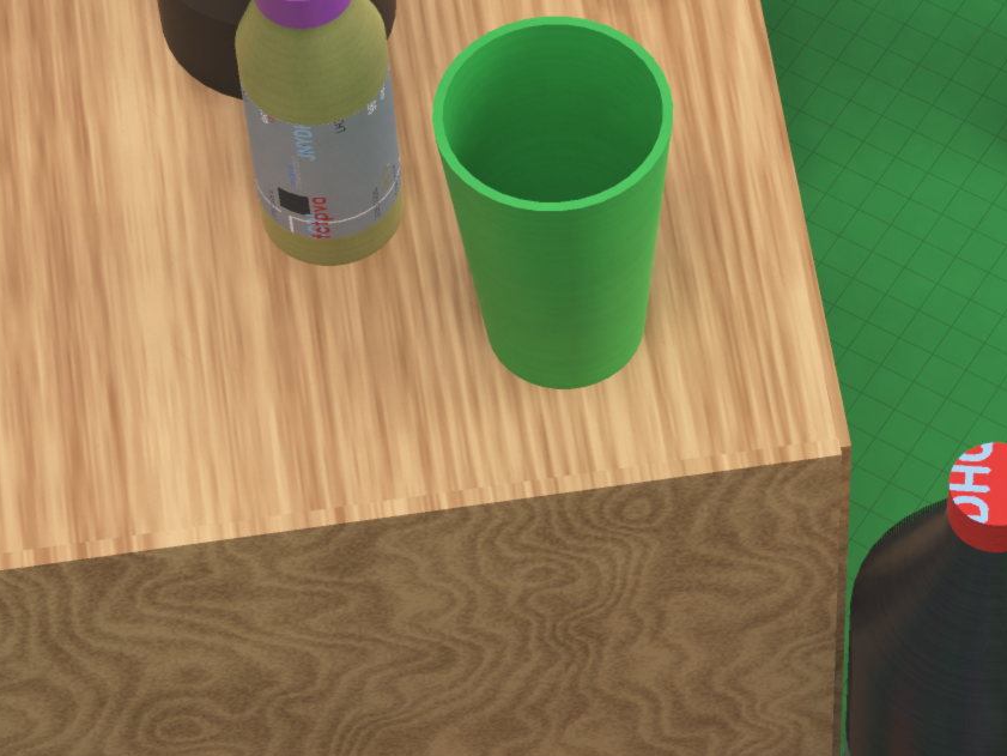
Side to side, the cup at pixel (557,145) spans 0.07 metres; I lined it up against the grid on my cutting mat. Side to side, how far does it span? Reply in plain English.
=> 0.07 metres wide.
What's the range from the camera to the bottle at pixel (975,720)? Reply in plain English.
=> That's 1.61 metres.
